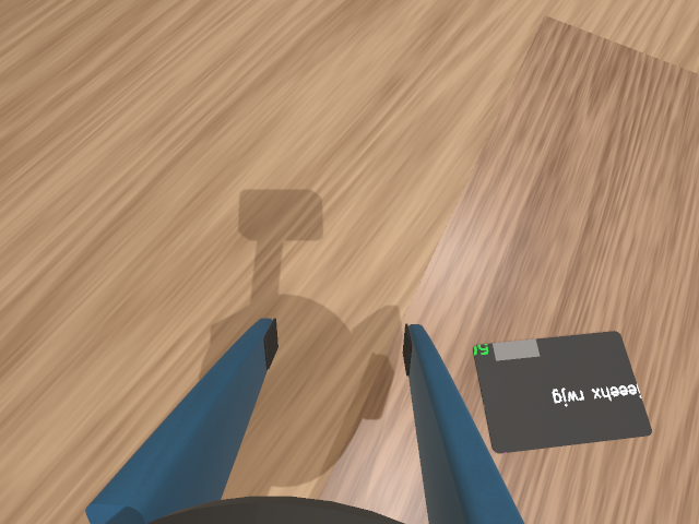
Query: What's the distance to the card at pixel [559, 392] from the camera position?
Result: approximately 6.9 in
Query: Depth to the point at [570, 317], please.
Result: approximately 7.4 in
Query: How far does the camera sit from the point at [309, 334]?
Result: approximately 7.1 in
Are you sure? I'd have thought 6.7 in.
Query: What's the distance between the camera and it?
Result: approximately 7.1 in
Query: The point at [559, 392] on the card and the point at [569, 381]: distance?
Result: approximately 0.3 in
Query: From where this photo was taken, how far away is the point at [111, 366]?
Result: approximately 6.8 in
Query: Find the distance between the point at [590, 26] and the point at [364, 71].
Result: approximately 7.2 in
